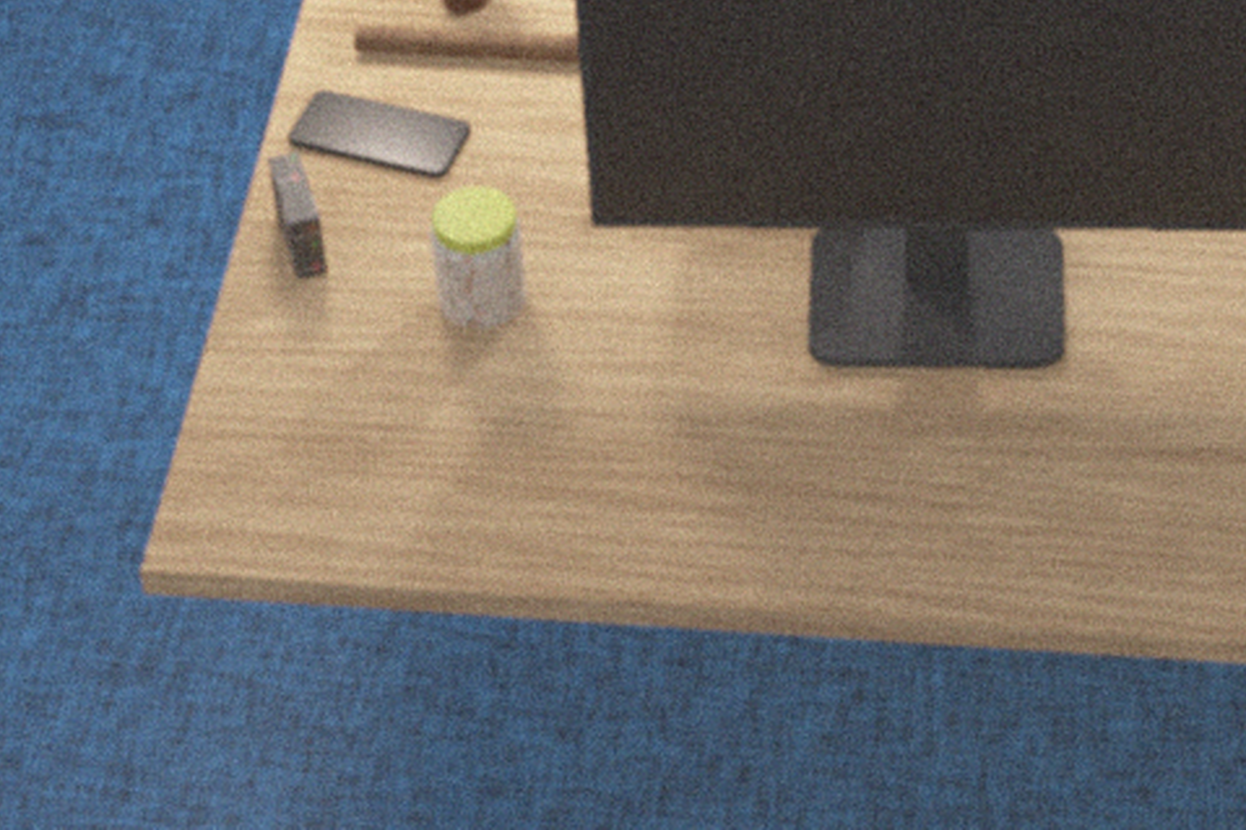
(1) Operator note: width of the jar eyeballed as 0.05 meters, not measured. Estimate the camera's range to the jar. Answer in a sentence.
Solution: I'd say 3.38 meters.
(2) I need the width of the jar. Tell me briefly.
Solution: roughly 0.07 meters
